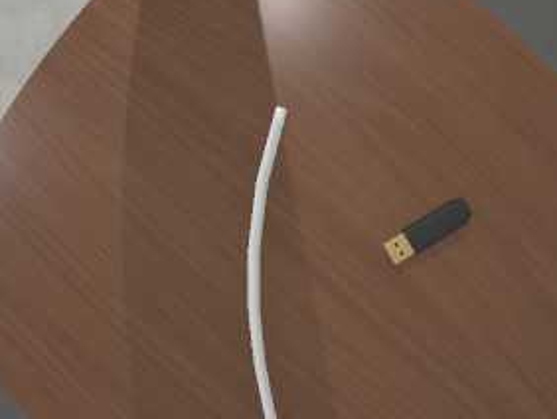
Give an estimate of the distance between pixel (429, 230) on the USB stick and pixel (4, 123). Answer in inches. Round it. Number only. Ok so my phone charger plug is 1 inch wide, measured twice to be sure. 11
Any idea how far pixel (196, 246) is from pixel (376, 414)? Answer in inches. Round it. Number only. 5
